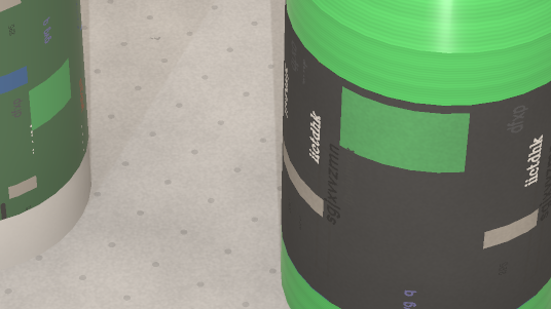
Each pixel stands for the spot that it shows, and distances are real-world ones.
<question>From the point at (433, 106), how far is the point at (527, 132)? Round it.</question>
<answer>2 cm</answer>
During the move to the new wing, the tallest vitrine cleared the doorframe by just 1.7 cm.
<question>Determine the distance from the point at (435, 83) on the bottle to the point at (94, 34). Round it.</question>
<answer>15 cm</answer>
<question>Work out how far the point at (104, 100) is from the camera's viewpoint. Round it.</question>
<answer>53 cm</answer>
